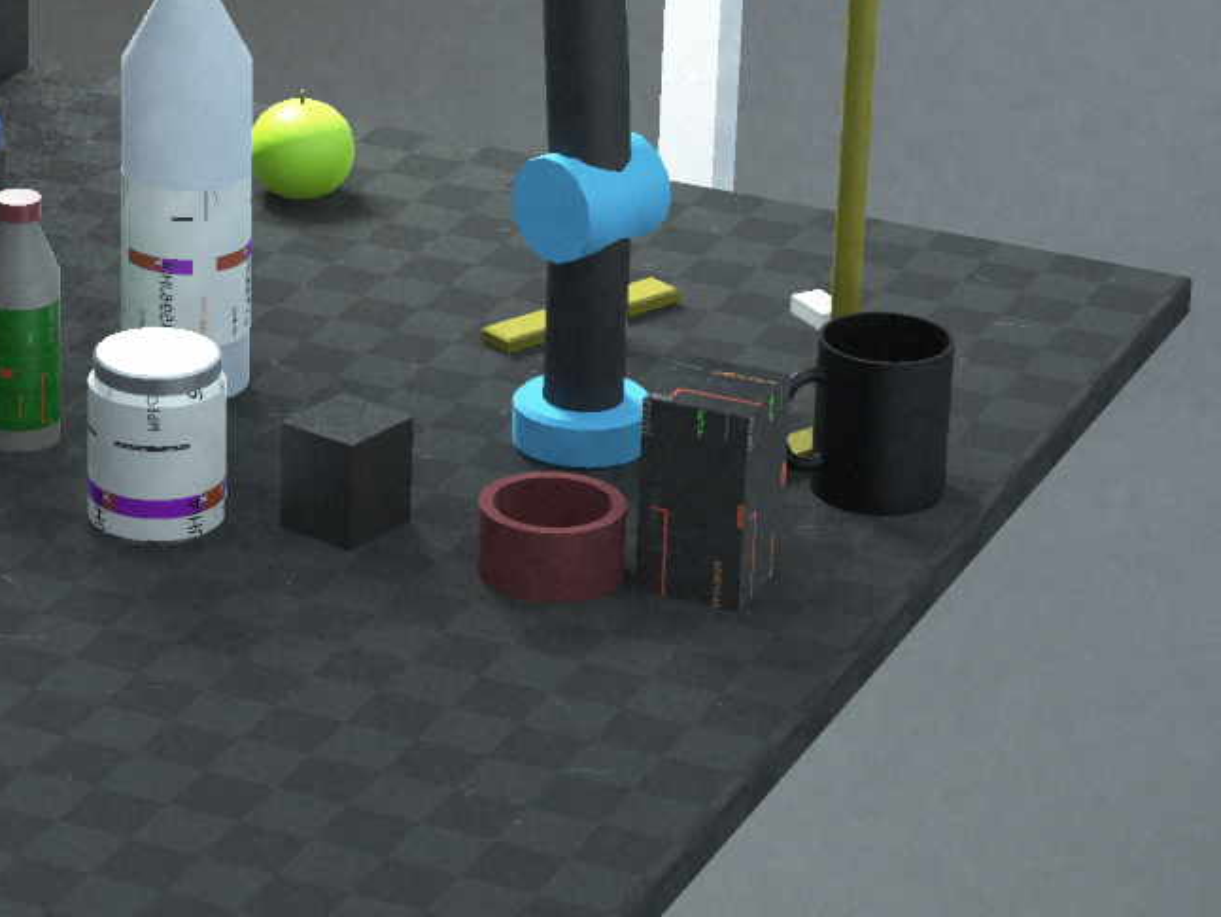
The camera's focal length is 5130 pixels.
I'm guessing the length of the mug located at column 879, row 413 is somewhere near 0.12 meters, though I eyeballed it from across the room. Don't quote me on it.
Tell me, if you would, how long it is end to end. Around 0.14 meters long.
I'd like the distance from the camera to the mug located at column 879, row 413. Approximately 3.33 meters.
